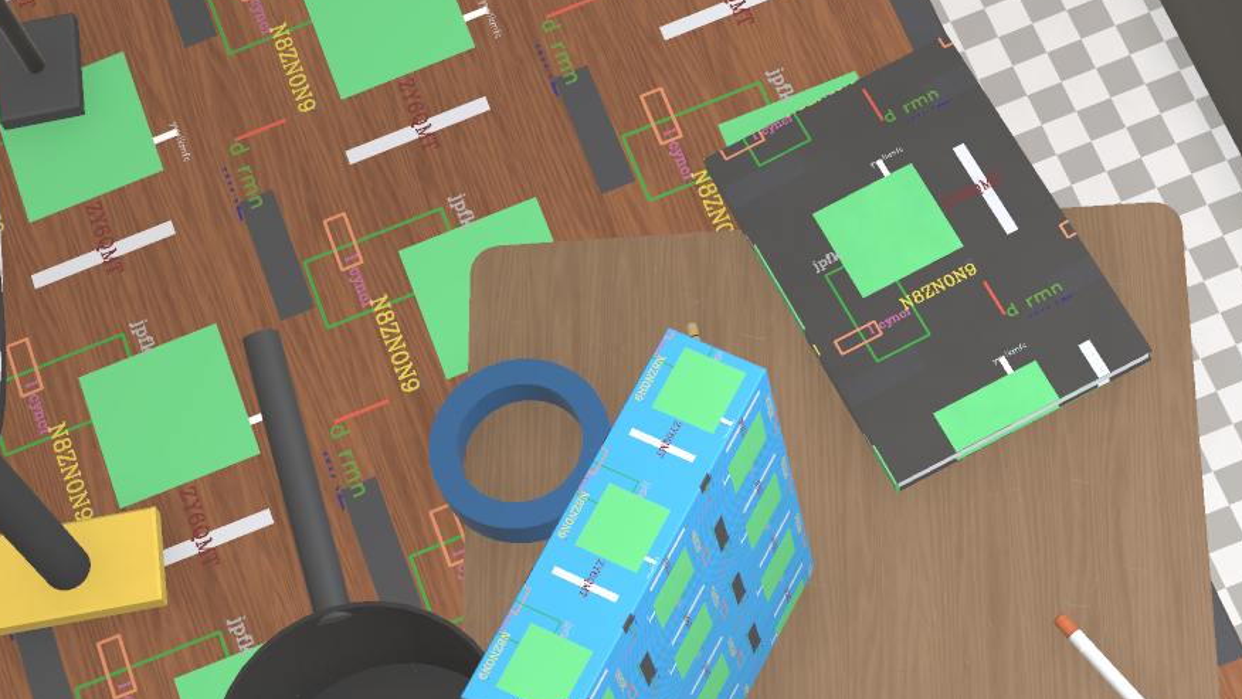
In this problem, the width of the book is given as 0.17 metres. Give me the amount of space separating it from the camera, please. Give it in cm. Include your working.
Physical size ≈ 17.0 cm (given)
Edge pixels: (802, 333), (1046, 188)
Size in pixels = √((1046 − 802)² + (333 − 188)²) = 284 px
Focal length ≈ 2930 px
Distance = focal length × physical size ÷ size in pixels = 2930 × 17.0 ÷ 284 = 175.4 cm
